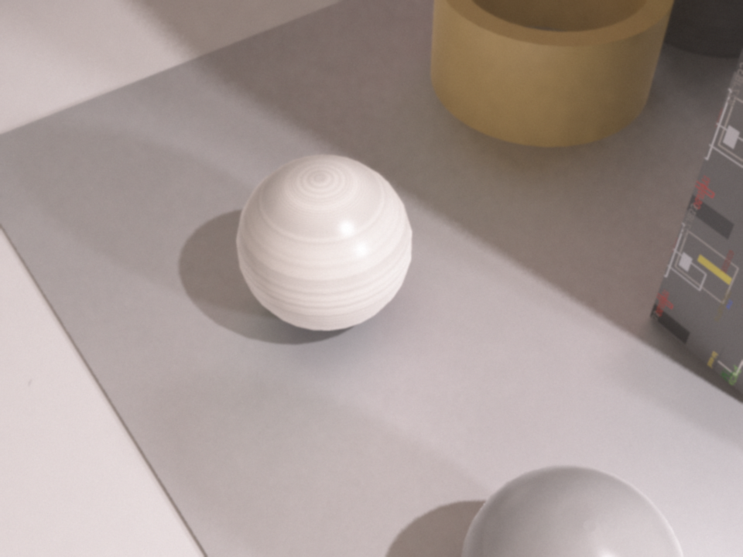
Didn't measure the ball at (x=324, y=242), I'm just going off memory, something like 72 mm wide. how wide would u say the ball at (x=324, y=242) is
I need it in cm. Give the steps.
Distance from the camera ≈ 29.3 cm
Endpoints: (237, 242), (411, 242)
Size in pixels = 411 - 237 = 174 px
Focal length ≈ 940 px
Real size = distance from the camera · size in pixels / focal length = 29.3 · 174 / 940 = 5.4 cm
